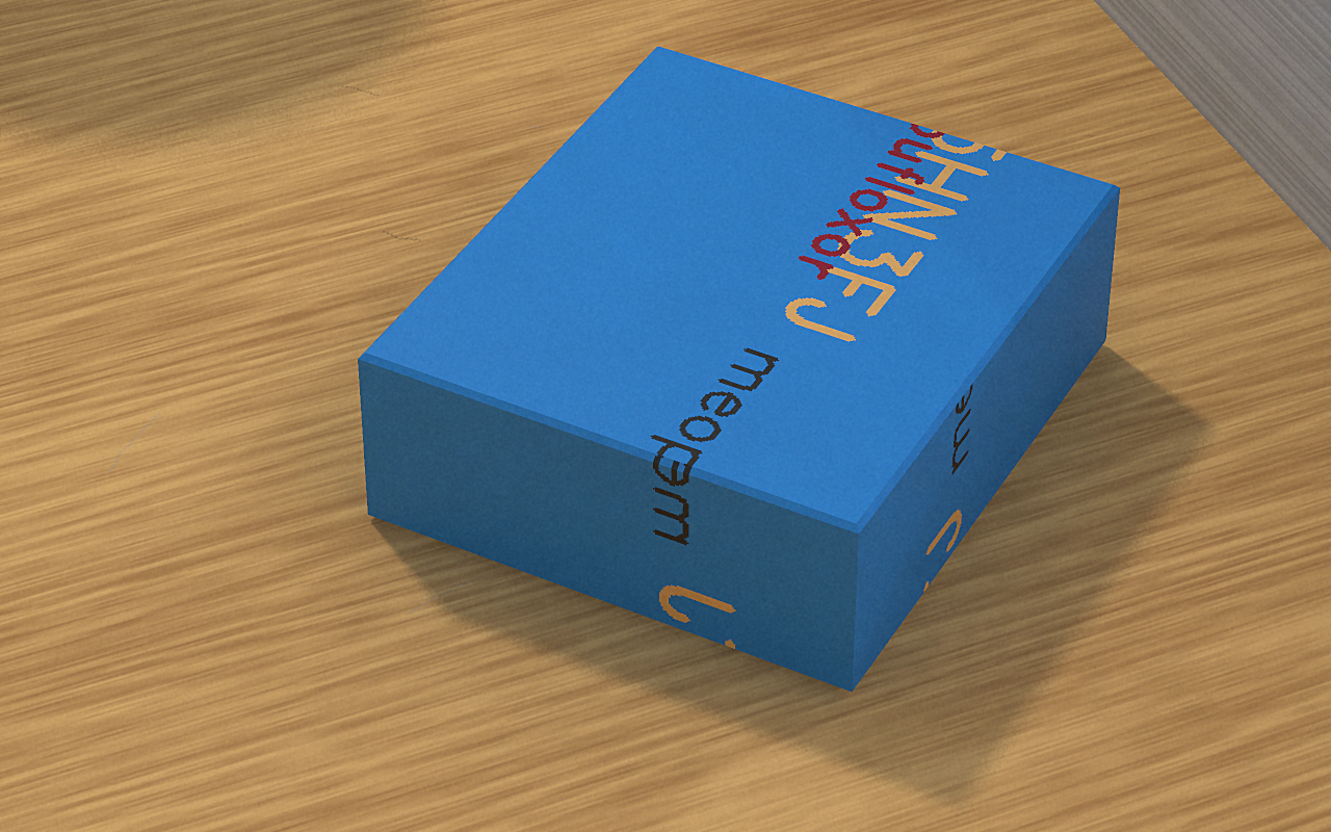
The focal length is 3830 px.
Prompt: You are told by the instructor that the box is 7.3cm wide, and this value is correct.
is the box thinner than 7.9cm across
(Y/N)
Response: Y

